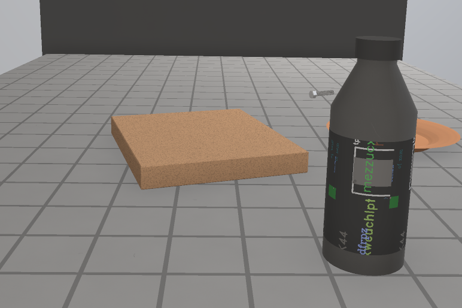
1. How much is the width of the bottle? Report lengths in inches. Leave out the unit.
2.2
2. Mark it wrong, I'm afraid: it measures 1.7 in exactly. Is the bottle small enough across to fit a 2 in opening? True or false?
true
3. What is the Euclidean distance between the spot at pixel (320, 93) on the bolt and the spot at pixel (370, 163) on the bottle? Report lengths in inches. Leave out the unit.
18.3
